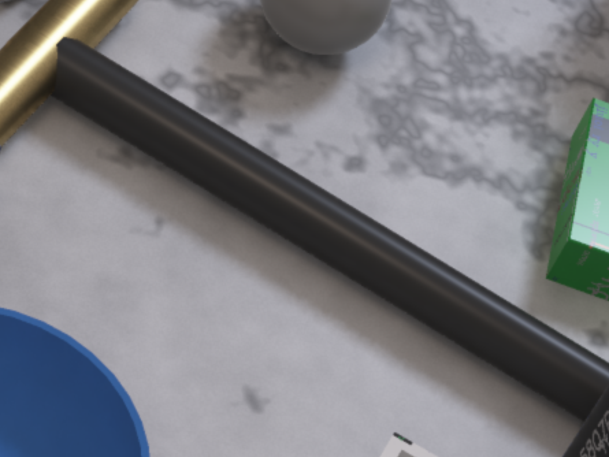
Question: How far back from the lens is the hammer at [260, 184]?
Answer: around 969 millimeters

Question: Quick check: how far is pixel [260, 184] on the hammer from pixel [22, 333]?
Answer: around 131 millimeters

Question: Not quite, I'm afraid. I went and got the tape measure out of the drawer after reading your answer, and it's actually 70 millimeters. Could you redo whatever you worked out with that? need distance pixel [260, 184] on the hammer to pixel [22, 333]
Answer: 70 millimeters

